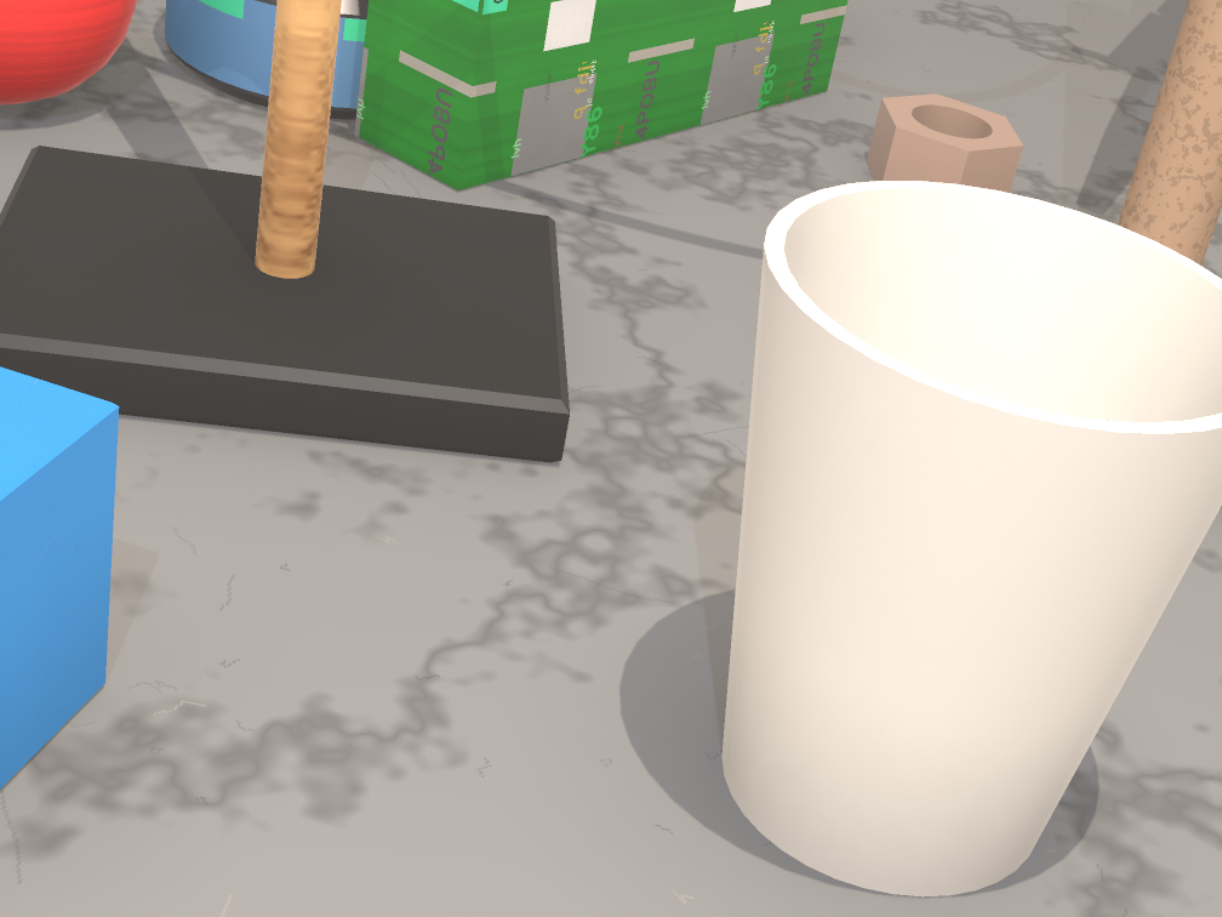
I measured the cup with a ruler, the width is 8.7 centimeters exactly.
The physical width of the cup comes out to 8.7 centimeters.
